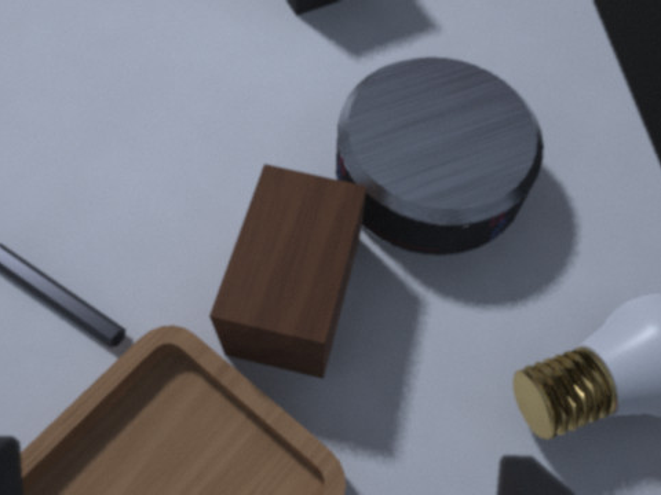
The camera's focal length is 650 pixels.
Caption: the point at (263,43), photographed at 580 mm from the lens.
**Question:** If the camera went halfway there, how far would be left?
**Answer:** 290 mm

